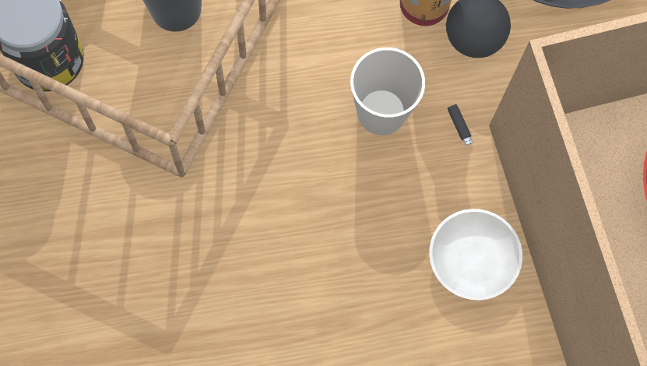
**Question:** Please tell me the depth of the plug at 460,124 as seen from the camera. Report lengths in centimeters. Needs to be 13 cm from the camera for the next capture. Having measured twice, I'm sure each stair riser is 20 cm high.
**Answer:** 121 cm

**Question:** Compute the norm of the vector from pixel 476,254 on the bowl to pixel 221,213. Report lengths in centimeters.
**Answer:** 26 cm

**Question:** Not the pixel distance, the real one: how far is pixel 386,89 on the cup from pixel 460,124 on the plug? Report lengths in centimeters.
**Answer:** 8 cm

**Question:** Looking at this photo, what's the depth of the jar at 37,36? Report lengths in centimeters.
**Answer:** 111 cm

